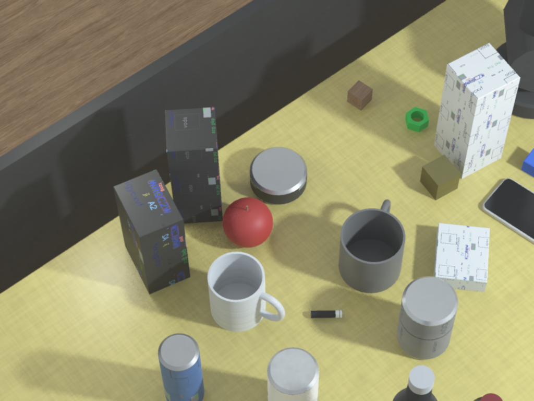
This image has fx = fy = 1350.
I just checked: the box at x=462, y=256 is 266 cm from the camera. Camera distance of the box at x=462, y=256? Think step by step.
Depth = 266.0 cm (from the question)
There's nothing to calculate: the depth is 266.0 cm.
